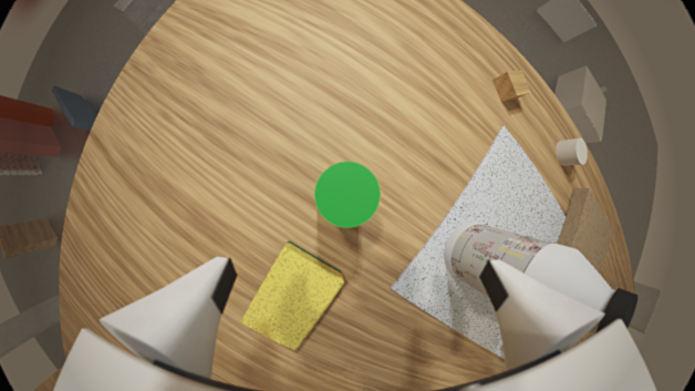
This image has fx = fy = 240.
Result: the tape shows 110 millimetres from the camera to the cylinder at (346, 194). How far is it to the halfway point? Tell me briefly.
That would be 55 millimetres.
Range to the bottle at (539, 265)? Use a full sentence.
The bottle at (539, 265) has a depth from the camera of 95 millimetres.
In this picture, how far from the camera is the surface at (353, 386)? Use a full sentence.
The z-distance from the camera to the surface at (353, 386) is 196 millimetres.
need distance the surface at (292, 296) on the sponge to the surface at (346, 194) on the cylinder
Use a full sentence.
Measured point to point, the surface at (292, 296) on the sponge and the surface at (346, 194) on the cylinder are 99 millimetres apart.
